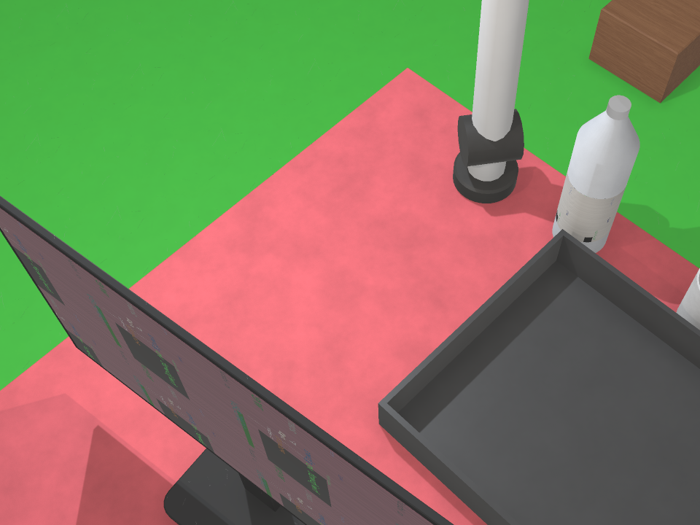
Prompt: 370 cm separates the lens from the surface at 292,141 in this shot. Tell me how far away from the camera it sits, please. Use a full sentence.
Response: The scene depth at the surface at 292,141 is 370 cm.

